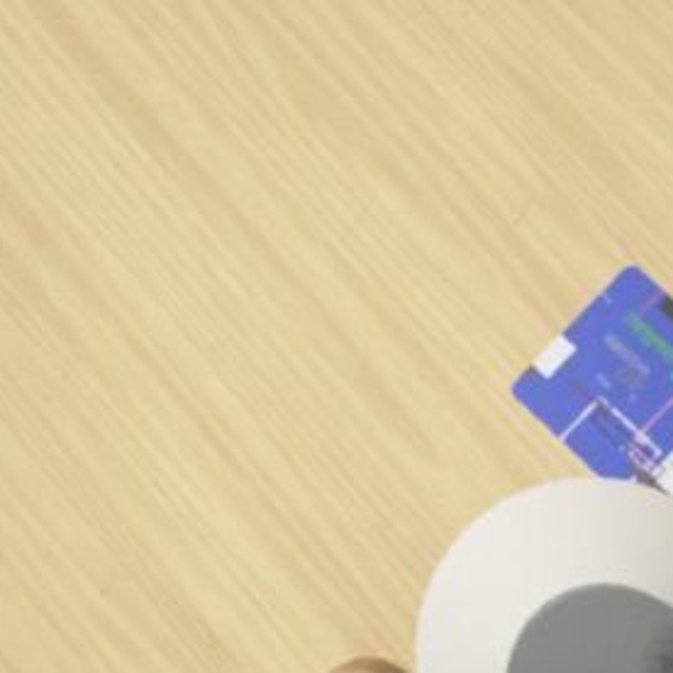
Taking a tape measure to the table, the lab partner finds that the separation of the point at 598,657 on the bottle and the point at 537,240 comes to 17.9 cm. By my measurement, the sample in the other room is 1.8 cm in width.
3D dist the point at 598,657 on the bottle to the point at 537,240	17.9 cm
